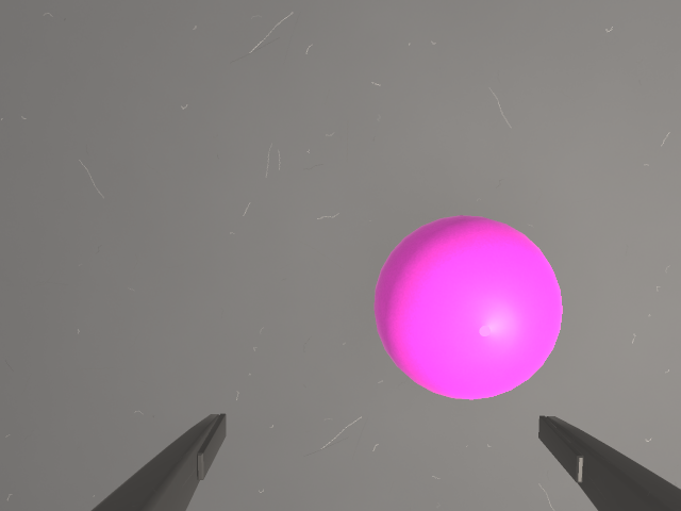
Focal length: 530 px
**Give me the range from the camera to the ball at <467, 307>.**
Looks like 6.4 inches.

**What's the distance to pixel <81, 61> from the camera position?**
Pixel <81, 61> sits about 8.8 inches away.

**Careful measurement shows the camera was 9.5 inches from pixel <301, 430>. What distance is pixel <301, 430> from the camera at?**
Based on your figure, 9.5 inches.

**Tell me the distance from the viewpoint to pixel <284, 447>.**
The camera is 9.6 inches from pixel <284, 447>.

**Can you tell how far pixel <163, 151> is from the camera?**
The depth is 8.9 inches.

